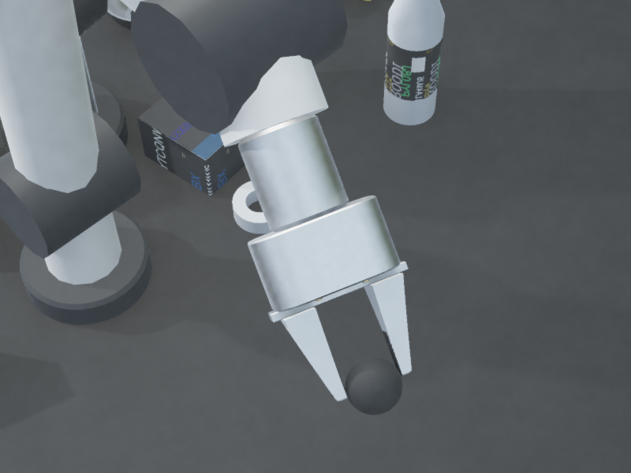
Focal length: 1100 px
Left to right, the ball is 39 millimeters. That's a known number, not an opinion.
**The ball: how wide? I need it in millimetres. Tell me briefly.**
39 millimetres wide.

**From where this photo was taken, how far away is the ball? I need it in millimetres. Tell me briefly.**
That's 748 millimetres.

